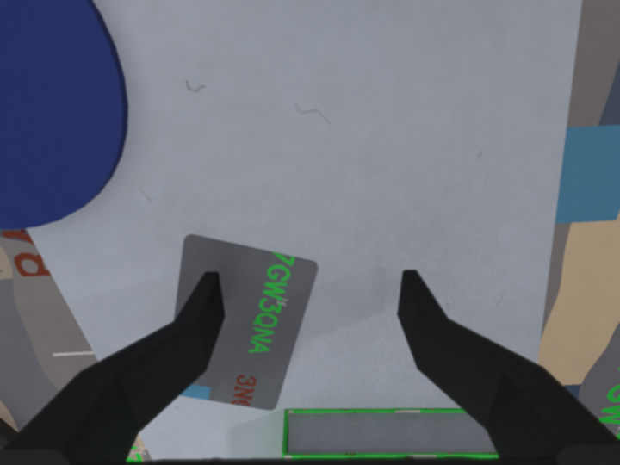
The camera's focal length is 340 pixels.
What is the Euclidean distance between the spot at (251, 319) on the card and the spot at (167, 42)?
10.7 cm

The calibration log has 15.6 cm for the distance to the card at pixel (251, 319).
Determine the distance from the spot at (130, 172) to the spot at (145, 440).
15.2 cm

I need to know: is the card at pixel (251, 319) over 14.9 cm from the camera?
yes

